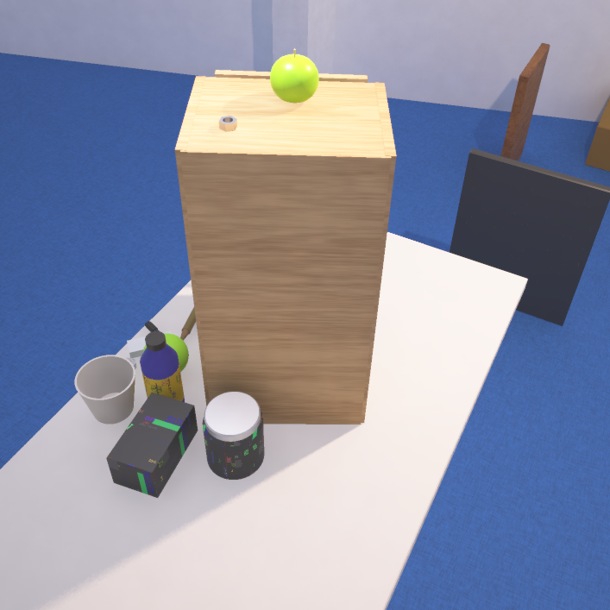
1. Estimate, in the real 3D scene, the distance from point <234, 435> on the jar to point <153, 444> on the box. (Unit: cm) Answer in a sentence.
It's about 13 cm.
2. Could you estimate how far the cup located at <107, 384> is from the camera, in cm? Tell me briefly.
116.6 cm, roughly.
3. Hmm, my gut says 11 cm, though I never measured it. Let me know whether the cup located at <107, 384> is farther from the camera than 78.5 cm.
yes
